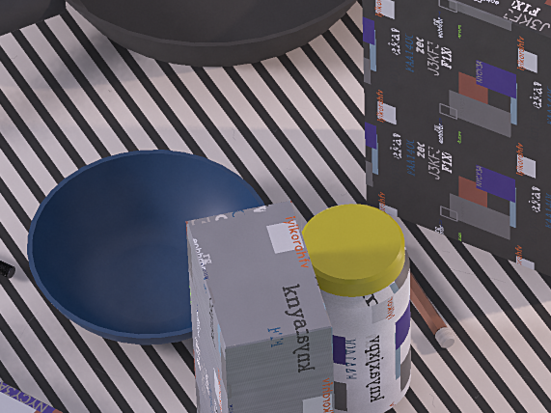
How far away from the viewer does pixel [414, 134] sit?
3.28 m
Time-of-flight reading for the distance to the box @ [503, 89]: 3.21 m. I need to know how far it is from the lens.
3.21 m
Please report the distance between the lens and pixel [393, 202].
3.34 m
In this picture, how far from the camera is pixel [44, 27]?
3.45 m
